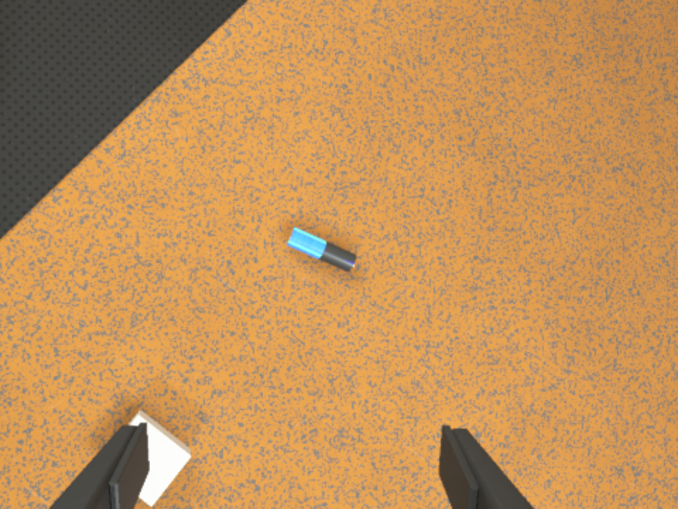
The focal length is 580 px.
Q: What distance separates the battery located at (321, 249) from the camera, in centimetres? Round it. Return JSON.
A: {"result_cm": 41}
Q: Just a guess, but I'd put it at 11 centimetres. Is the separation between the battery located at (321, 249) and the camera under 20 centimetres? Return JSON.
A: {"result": false}
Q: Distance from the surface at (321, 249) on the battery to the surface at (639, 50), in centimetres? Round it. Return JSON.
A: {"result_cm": 34}
